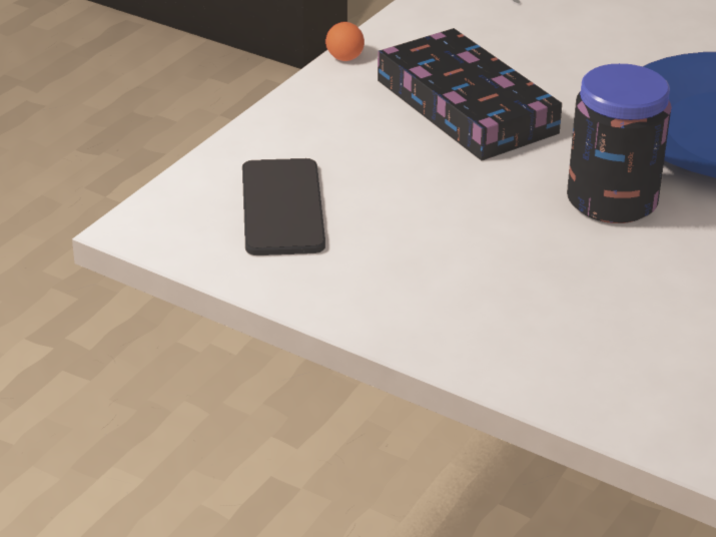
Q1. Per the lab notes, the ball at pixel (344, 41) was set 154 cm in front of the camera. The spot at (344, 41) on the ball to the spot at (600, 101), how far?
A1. around 34 cm

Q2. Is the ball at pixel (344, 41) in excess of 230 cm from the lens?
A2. no

